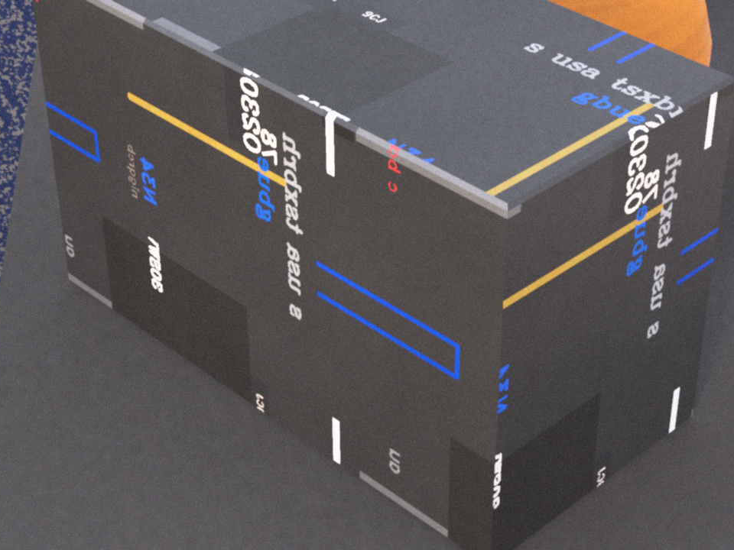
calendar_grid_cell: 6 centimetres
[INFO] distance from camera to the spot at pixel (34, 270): 40 centimetres.
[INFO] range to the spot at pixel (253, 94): 31 centimetres.
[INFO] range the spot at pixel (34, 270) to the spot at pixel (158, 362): 5 centimetres.
